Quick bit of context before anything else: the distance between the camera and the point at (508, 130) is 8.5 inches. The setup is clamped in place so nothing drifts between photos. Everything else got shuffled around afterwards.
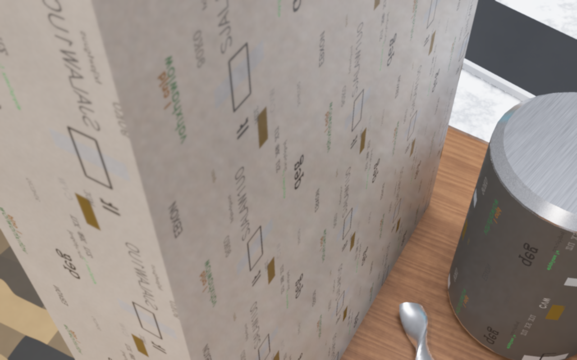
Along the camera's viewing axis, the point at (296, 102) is 4.7 inches out.
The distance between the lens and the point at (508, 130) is 8.5 inches.
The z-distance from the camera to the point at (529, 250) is 8.3 inches.
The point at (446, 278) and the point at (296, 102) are 7.2 inches apart.
